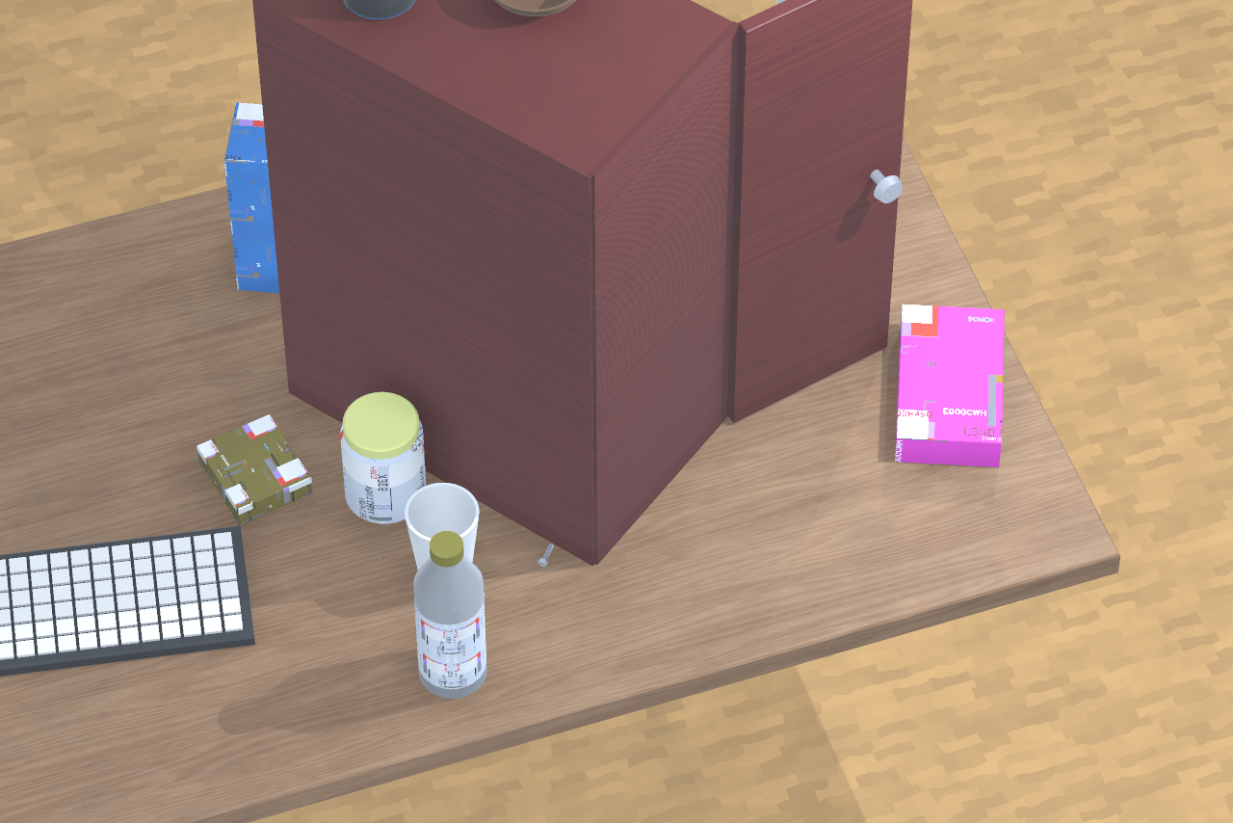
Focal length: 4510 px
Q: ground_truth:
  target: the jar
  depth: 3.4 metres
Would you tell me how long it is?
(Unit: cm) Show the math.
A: Distance from the camera = 340.0 cm, as given
Edge pixels: (378, 392), (388, 522)
Apparent size = sqrt((388 - 378)^2 + (522 - 392)^2) = 130 px
True size = distance from the camera * apparent size / focal length = 340.0 * 130 / 4510 = 9.8 cm
